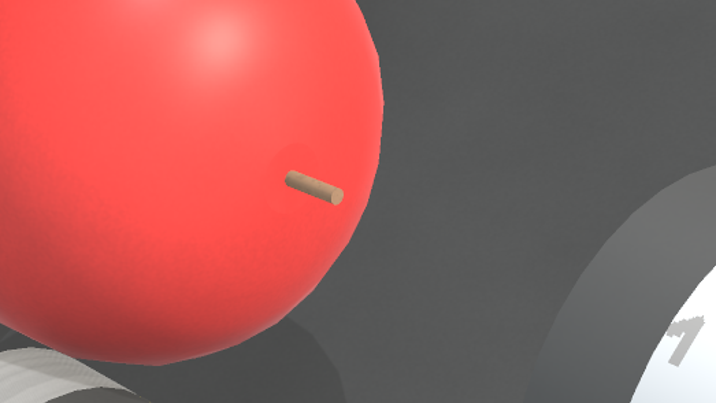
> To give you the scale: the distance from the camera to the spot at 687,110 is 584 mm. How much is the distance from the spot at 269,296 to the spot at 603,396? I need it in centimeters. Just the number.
11.1
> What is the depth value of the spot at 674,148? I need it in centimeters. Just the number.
58
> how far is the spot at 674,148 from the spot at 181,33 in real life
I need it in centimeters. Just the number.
10.1
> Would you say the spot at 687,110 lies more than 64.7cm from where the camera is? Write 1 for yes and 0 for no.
0
